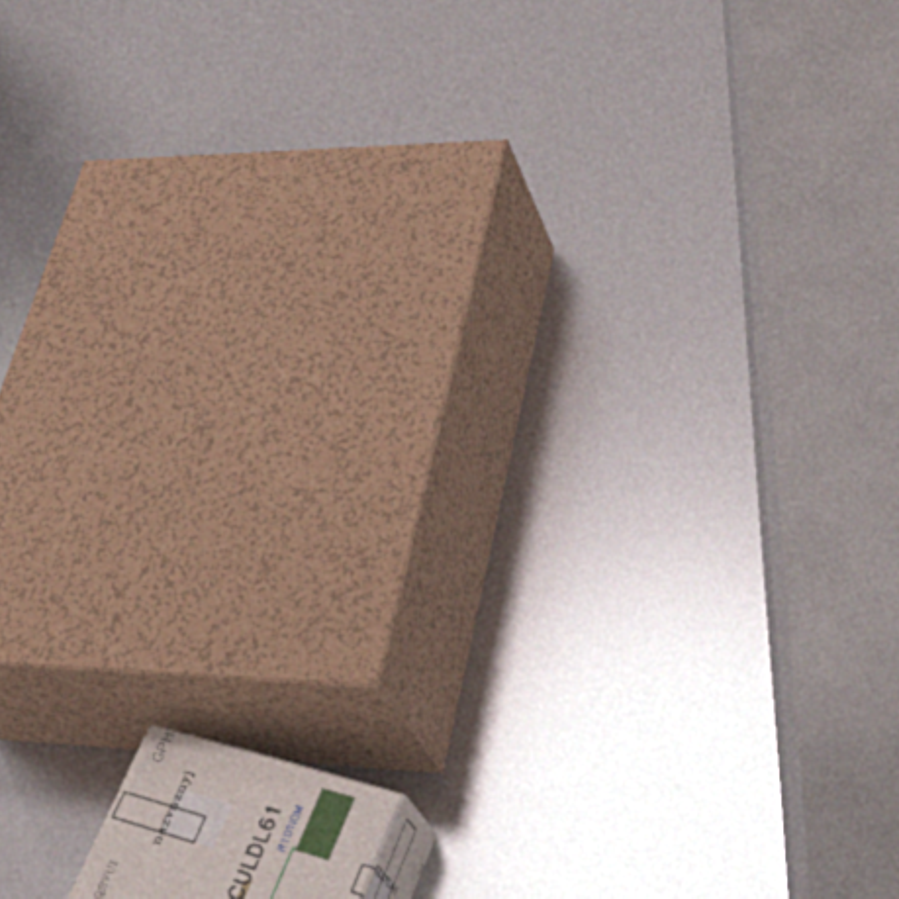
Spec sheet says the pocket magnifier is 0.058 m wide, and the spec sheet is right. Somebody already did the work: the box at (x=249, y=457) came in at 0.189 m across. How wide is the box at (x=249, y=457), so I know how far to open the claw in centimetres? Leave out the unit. 18.9
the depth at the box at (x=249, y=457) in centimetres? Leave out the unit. 68.4
